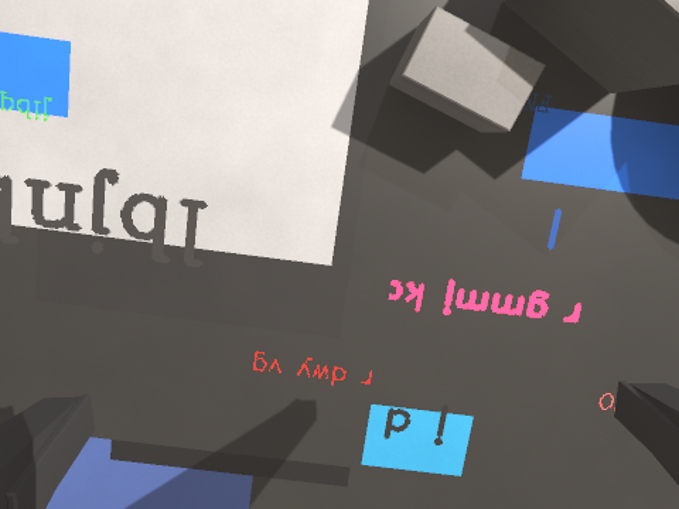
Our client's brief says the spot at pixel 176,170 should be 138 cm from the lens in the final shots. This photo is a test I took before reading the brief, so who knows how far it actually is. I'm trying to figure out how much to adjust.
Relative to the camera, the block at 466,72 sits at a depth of 17 cm.
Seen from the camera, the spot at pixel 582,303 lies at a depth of 22 cm.
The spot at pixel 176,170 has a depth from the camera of 20 cm.
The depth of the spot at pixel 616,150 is 21 cm.
